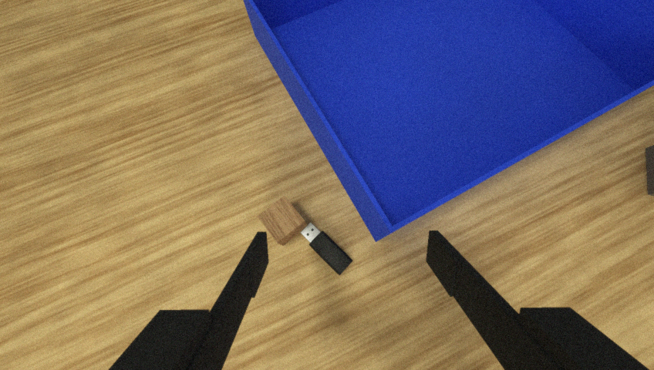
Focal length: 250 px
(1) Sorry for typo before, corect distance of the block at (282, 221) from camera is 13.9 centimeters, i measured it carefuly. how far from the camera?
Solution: 13.9 centimeters.
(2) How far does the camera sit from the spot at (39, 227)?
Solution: About 16 centimeters.
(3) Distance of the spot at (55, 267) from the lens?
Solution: About 15.2 centimeters.
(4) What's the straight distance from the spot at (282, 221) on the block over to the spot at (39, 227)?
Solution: About 15.7 centimeters.
